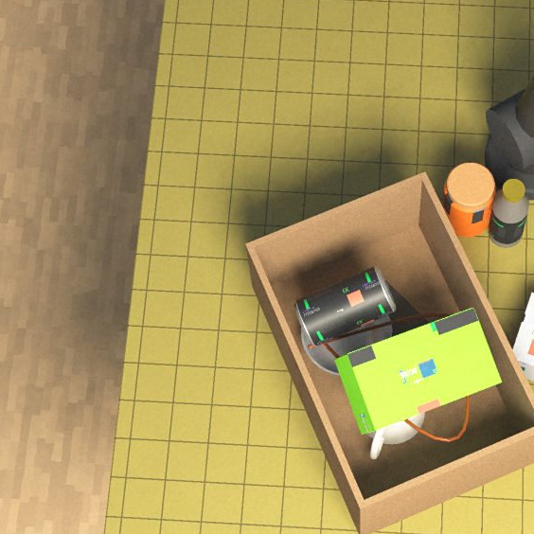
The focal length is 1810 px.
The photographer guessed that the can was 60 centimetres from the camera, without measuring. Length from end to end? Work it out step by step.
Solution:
Depth: about 236.2 cm
Edge pixels: (301, 325), (387, 287)
Size in the image = sqrt((387 - 301)^2 + (325 - 287)^2) = 94 px
Actual size = depth * size in the image / focal length = 236.2 * 94 / 1810 = 12.3 cm
